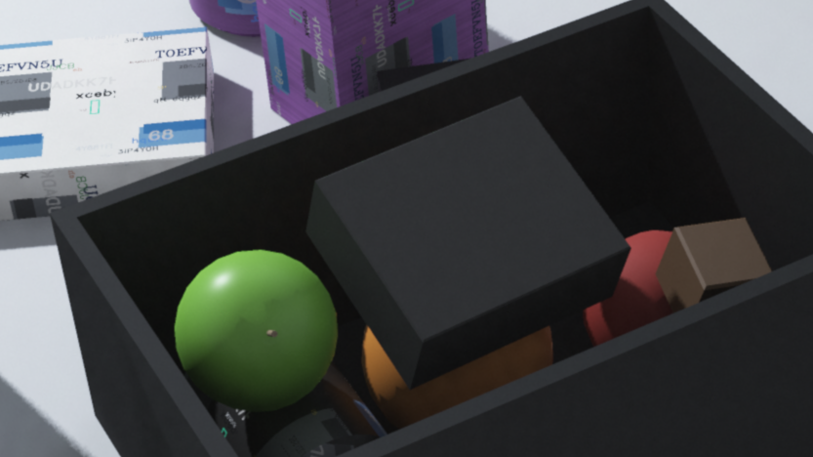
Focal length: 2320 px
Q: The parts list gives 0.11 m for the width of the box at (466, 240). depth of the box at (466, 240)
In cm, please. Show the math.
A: Real size = 11.0 cm, as given
Opposite edges: (346, 292), (584, 183)
Apparent size = √((584 - 346)² + (292 - 183)²) = 262 px
Depth = focal length × real size / apparent size = 2320 × 11.0 / 262 = 97.4 cm
